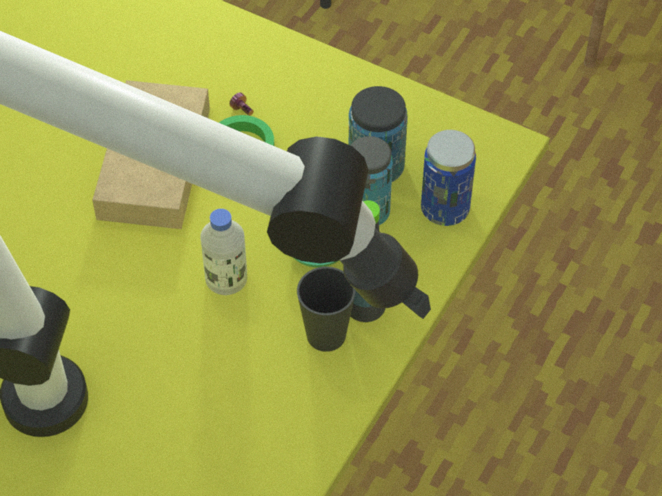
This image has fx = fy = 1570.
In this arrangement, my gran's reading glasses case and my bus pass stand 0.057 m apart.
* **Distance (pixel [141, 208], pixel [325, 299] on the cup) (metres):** 0.3
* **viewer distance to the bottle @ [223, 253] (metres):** 2.2
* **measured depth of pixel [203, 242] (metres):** 2.2
